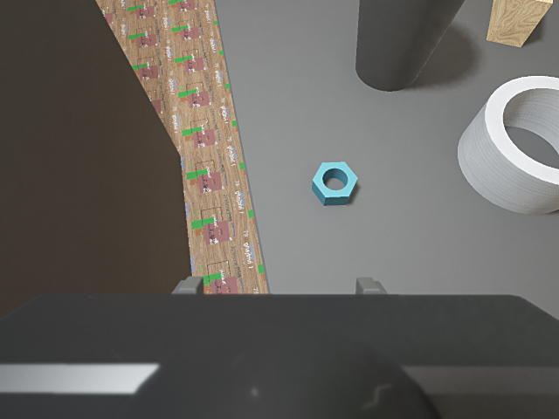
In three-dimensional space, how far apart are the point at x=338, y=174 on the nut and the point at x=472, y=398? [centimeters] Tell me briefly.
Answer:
It's about 23.3 centimeters.
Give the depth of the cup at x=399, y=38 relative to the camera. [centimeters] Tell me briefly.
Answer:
Depth: 27.4 centimeters.
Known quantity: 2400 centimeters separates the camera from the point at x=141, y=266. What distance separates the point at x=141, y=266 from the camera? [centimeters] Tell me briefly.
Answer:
I think there's been a mix-up: it looks like 74 centimeters, not 2400 centimeters.
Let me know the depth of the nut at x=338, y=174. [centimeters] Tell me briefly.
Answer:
29 centimeters, roughly.
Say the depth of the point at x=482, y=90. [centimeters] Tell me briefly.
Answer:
It's 33.2 centimeters away.
